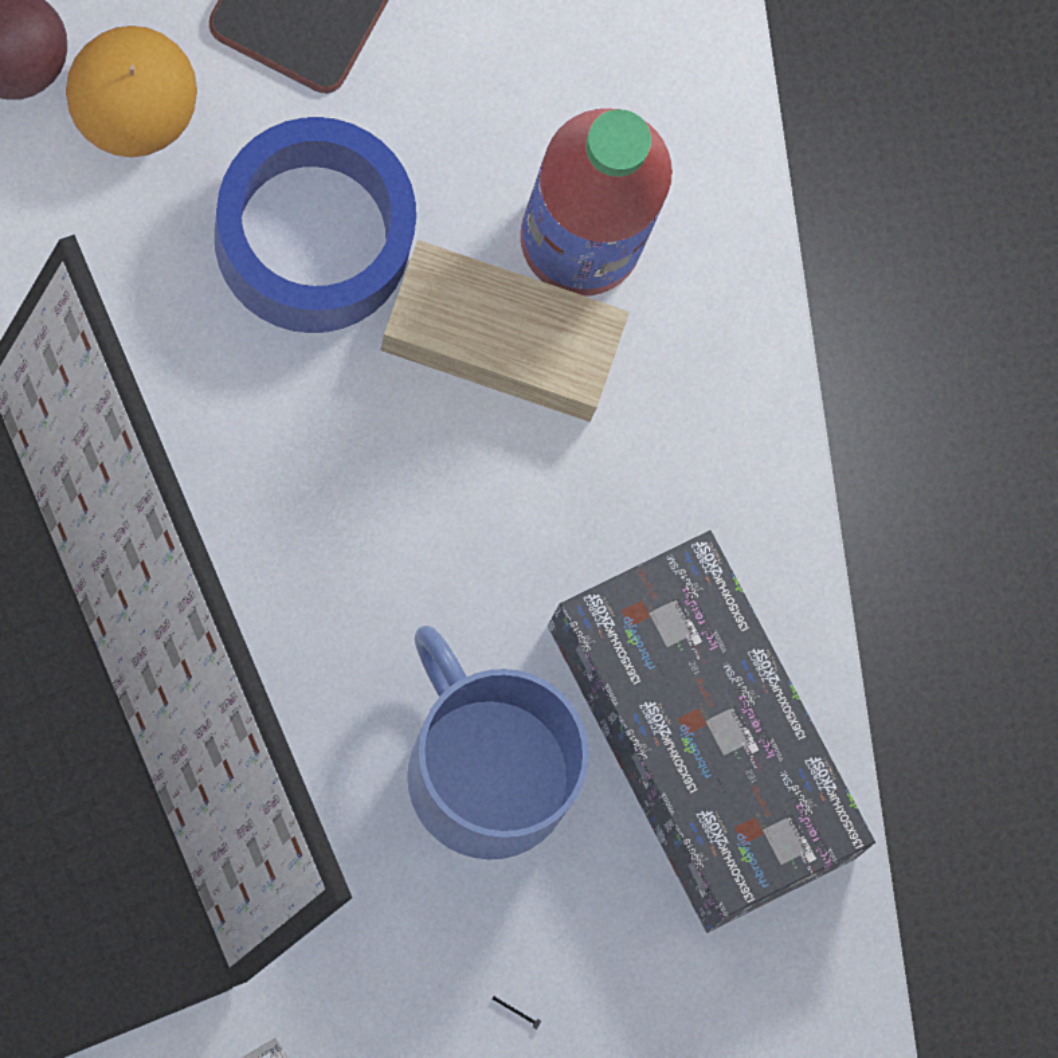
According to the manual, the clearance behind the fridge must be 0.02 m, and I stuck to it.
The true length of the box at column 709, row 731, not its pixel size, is 0.18 m.
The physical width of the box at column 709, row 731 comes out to 0.09 m.
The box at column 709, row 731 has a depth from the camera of 2.29 m.
